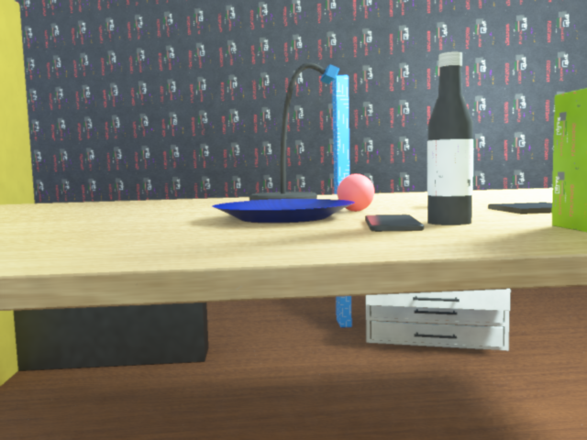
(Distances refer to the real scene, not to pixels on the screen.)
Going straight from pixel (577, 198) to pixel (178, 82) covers 4107 millimeters.
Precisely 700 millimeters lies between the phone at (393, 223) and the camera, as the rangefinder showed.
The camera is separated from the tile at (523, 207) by 861 millimeters.
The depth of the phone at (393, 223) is 700 millimeters.
